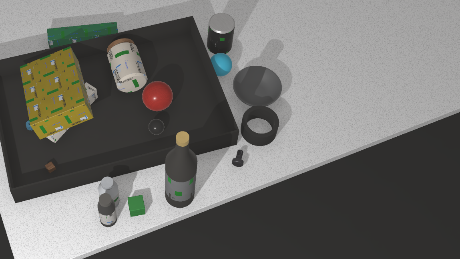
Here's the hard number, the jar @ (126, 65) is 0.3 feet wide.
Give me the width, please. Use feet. 0.3 feet
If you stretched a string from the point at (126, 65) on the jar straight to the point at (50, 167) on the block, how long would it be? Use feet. Approx. 1.2 feet
